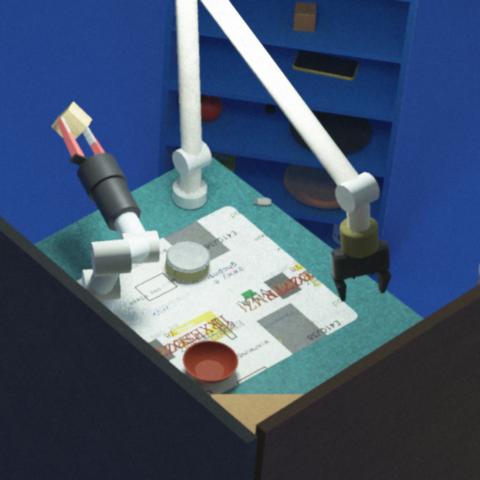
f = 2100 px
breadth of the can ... 0.08 m
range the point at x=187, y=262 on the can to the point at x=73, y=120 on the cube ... 0.35 m
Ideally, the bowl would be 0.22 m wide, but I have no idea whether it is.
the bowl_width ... 0.1 m
